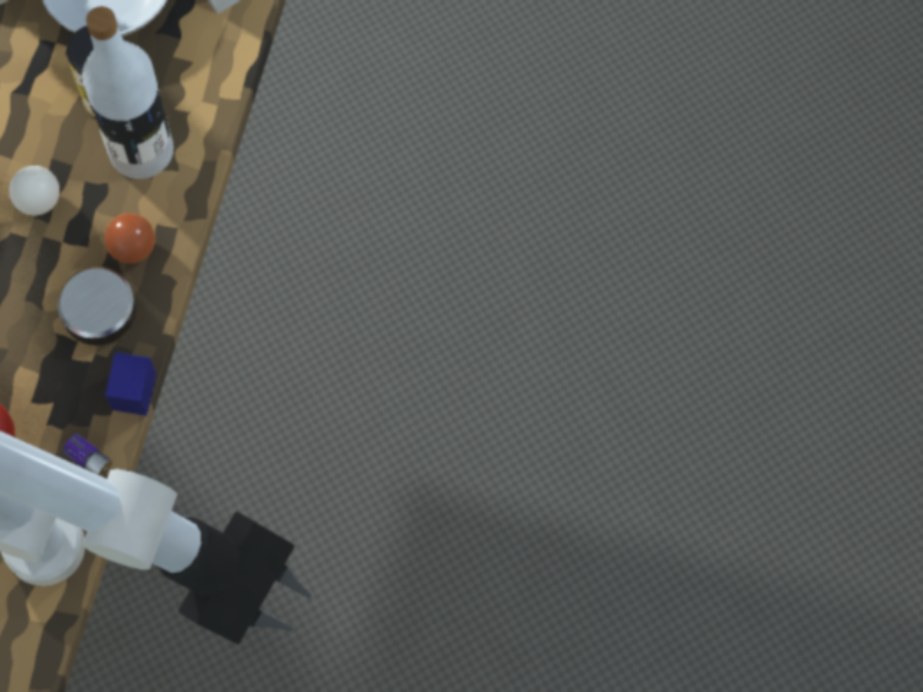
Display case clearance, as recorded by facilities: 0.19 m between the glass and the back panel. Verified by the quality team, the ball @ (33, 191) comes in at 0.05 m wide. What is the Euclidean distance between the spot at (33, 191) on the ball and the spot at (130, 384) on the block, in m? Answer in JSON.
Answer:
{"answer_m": 0.24}
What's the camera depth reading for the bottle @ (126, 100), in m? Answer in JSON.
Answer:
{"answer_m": 1.8}
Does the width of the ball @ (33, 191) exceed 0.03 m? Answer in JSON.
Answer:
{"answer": true}
